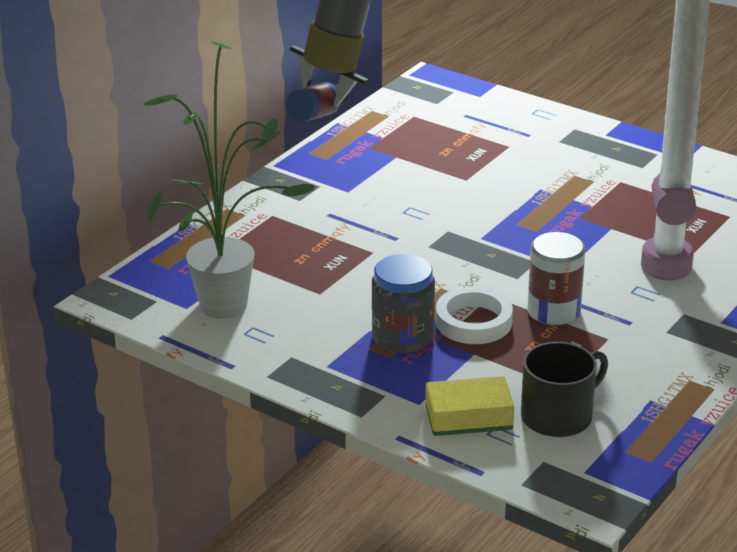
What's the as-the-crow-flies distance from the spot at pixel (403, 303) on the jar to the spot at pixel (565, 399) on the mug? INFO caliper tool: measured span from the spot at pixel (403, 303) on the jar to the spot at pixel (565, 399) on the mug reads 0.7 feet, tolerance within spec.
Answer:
0.7 feet
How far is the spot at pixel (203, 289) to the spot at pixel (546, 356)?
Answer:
~1.3 feet
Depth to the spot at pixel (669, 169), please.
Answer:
~6.2 feet
